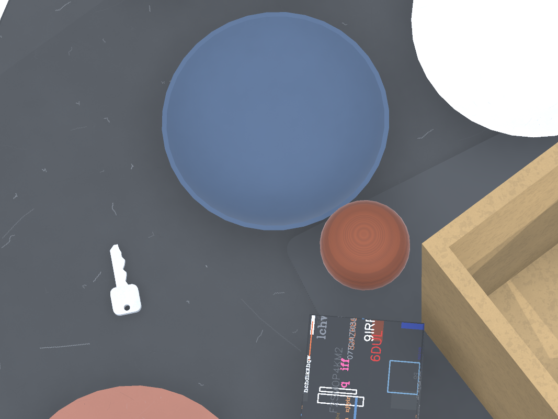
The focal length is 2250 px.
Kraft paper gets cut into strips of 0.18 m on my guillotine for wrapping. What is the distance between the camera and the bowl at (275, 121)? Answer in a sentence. I'd say 1.47 m.
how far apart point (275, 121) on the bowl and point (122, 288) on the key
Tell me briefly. 0.15 m
